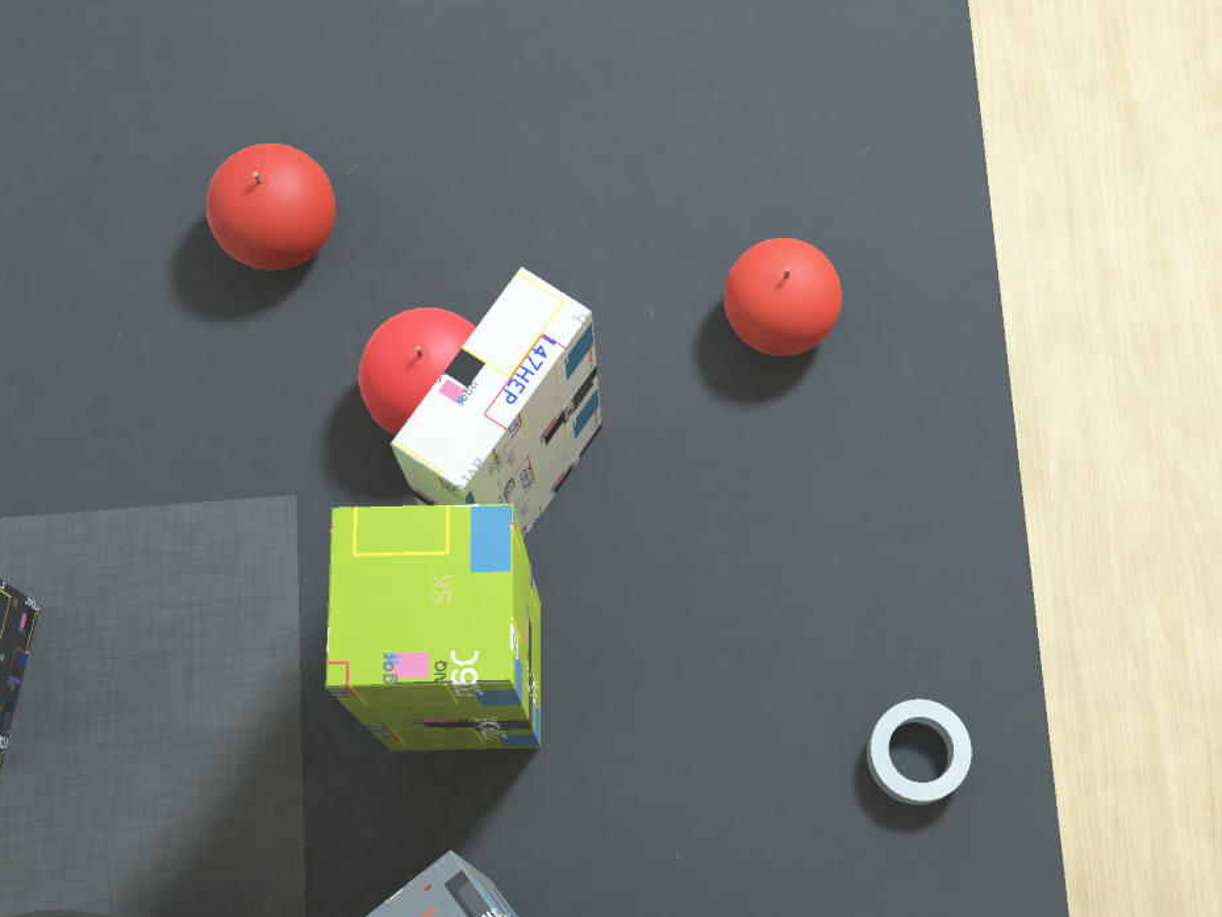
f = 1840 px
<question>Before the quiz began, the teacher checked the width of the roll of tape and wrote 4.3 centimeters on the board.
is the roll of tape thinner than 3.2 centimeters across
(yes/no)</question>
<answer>no</answer>
